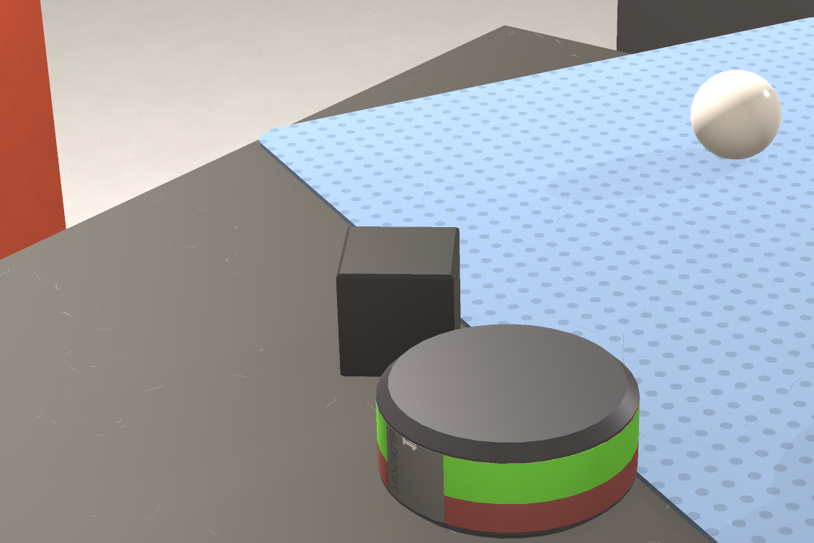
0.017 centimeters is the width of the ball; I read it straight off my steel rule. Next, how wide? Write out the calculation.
0.017 centimeters can't be right, so I'll go by the picture.
Distance ≈ 84.5 cm
Endpoints: (691, 114), (781, 114)
Size in pixels = 781 - 691 = 90 px
Focal length ≈ 1920 px
Actual size = distance × size in pixels / focal length = 84.5 × 90 / 1920 = 4.0 cm
